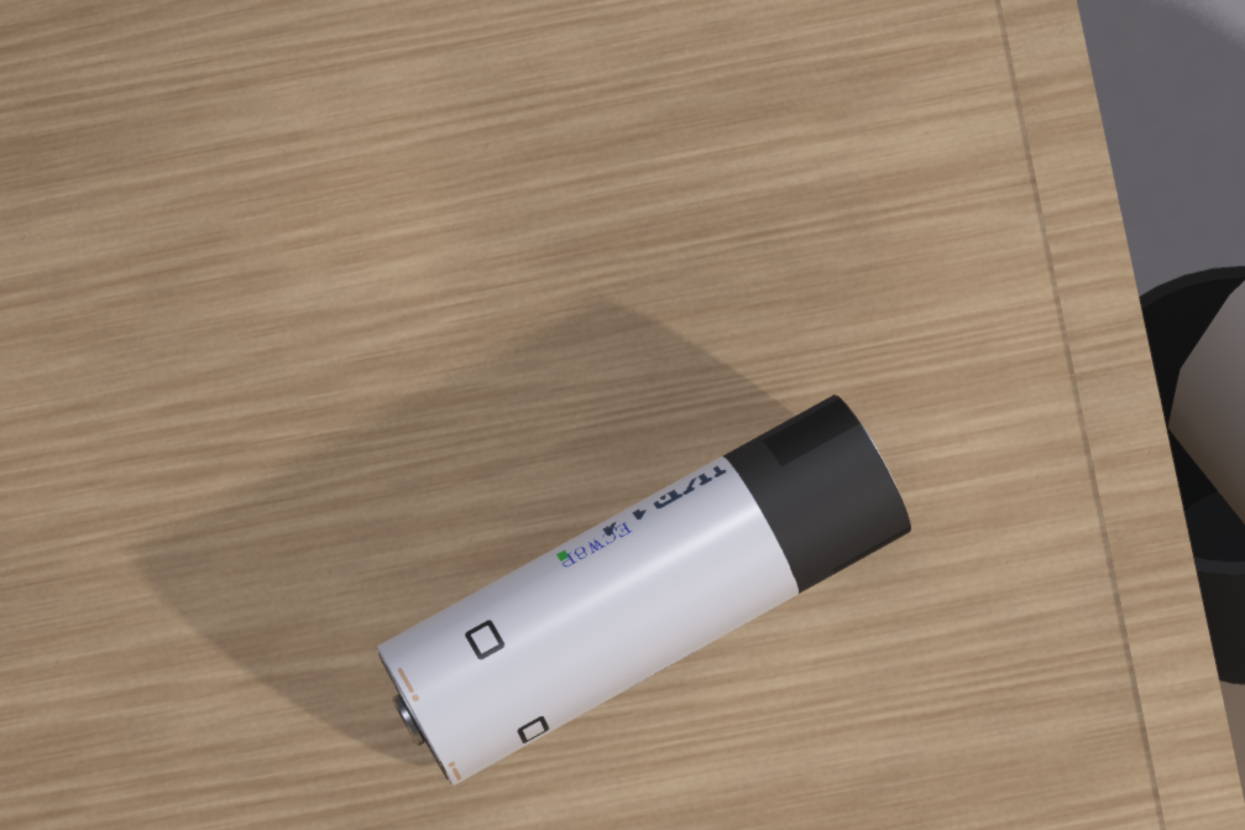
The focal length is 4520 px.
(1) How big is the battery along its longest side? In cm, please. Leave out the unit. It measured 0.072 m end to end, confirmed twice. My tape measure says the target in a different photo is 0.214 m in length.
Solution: 7.2
